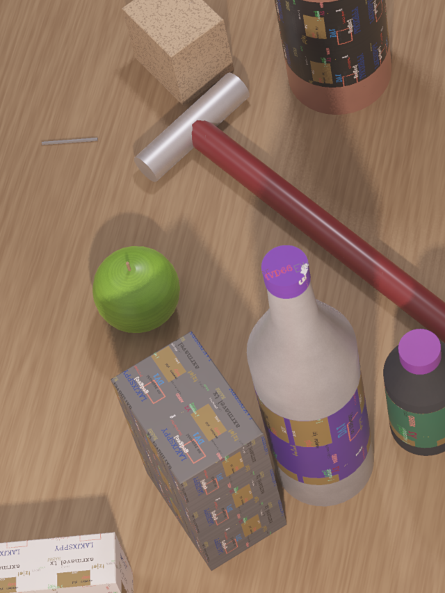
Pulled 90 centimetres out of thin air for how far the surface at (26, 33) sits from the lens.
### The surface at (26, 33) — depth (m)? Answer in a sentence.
Measured from the camera, the surface at (26, 33) is 1.82 m away.

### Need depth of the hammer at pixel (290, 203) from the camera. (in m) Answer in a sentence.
The distance between the lens and the hammer at pixel (290, 203) is 1.67 m.

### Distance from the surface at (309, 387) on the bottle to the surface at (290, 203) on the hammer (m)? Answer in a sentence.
The segment joining the surface at (290, 203) on the hammer and the surface at (309, 387) on the bottle has a length of 0.3 m.

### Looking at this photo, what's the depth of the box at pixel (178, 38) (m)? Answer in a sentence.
The box at pixel (178, 38) has a depth from the camera of 1.7 m.

